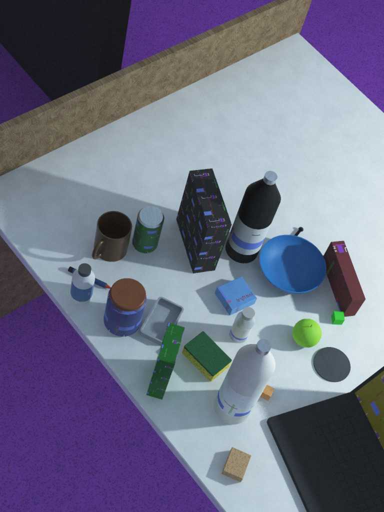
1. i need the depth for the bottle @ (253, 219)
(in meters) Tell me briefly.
The depth is 2.14 metres.
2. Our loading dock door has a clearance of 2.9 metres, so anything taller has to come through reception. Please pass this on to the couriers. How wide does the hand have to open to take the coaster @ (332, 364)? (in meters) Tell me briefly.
It's about 0.09 metres across.
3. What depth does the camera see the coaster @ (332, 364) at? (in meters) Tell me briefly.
About 2.18 metres.
